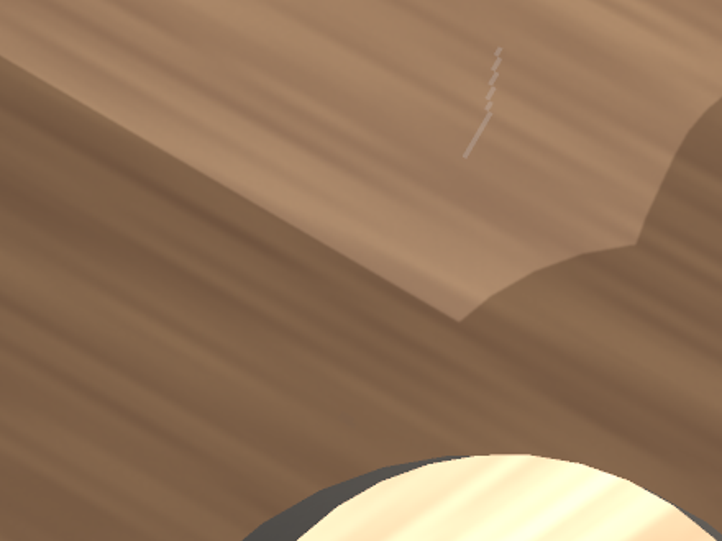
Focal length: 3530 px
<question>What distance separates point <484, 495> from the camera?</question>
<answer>Roughly 0.182 meters</answer>
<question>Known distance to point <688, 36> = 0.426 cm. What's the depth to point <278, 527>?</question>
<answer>Roughly 0.272 meters</answer>
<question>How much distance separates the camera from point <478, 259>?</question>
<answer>Roughly 0.421 meters</answer>
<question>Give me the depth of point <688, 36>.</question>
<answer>I think there's been a mix-up: it looks like 0.426 meters, not 0.426 cm.</answer>
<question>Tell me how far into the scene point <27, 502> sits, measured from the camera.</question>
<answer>Roughly 0.416 meters</answer>
